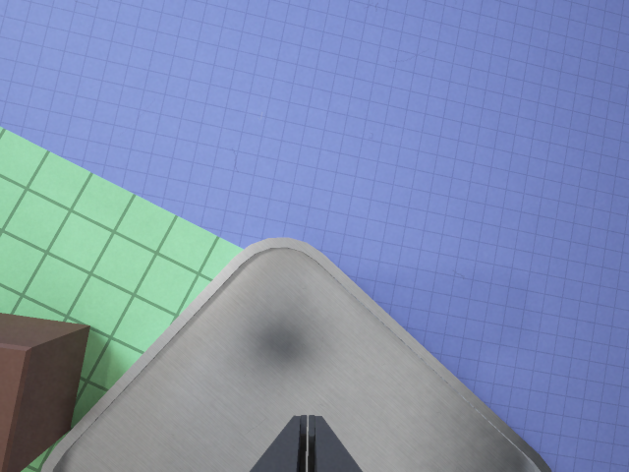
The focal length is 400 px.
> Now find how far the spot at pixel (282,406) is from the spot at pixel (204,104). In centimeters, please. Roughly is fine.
17 centimetres
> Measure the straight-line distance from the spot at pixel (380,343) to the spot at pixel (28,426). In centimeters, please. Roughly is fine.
16 centimetres
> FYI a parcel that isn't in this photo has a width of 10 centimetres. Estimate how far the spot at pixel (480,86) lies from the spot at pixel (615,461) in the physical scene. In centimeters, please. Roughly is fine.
23 centimetres
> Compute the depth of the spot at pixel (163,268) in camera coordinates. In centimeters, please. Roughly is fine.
21 centimetres
